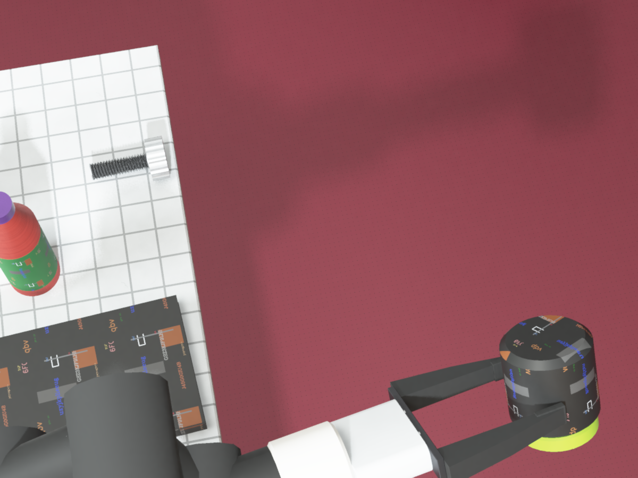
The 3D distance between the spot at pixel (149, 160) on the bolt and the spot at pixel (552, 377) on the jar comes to 538 millimeters.
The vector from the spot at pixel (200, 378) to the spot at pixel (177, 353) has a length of 38 millimeters.
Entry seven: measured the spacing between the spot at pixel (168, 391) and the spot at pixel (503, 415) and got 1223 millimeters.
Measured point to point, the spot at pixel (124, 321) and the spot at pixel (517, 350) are 480 millimeters apart.
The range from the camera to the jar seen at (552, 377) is 1062 millimeters.
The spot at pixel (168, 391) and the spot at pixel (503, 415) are 1223 millimeters apart.
